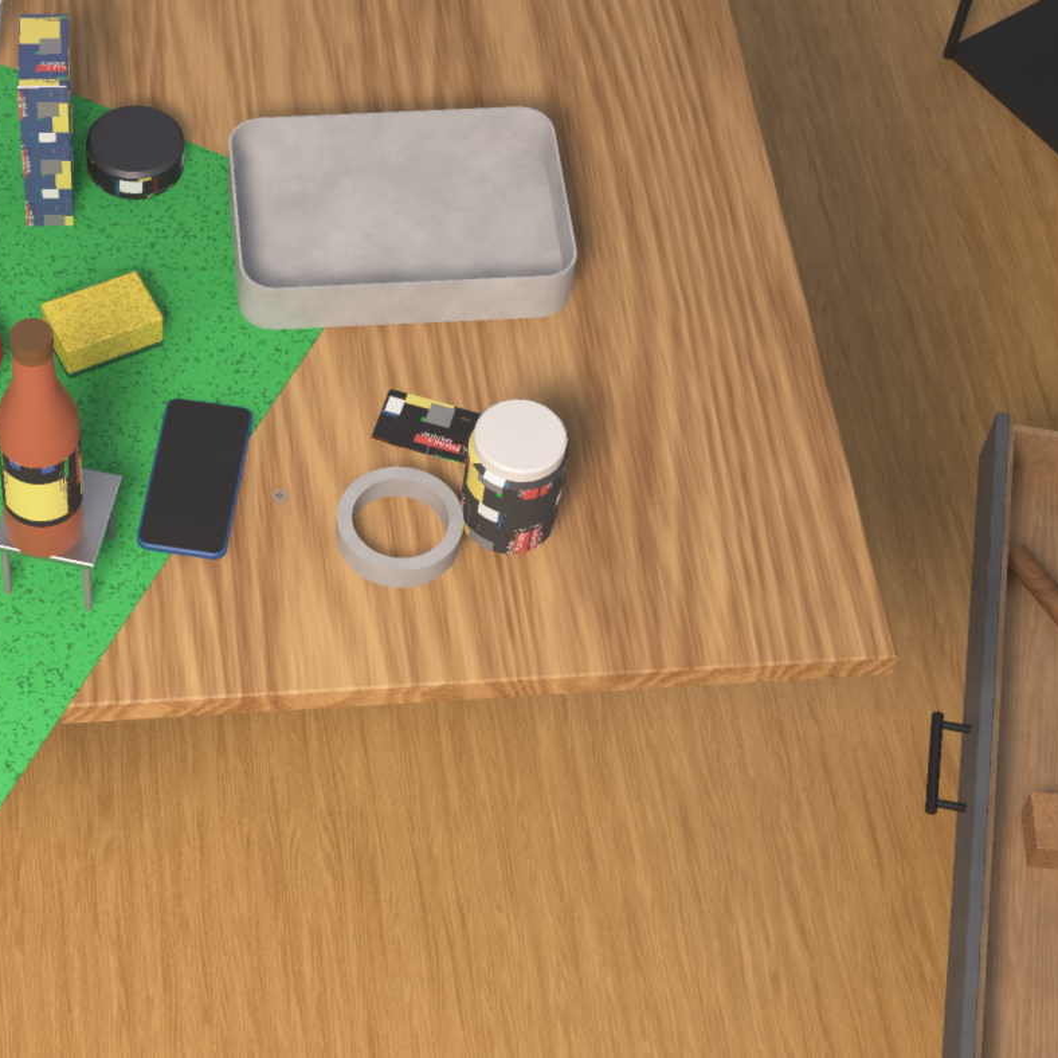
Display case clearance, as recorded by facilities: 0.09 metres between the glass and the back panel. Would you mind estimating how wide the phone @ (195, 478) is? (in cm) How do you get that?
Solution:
Depth ≈ 218.6 cm
Endpoints: (152, 470), (238, 487)
Apparent size = √((238 - 152)² + (487 - 470)²) = 88 px
Focal length ≈ 2740 px
True size = depth × apparent size / focal length = 218.6 × 88 / 2740 = 7.0 cm
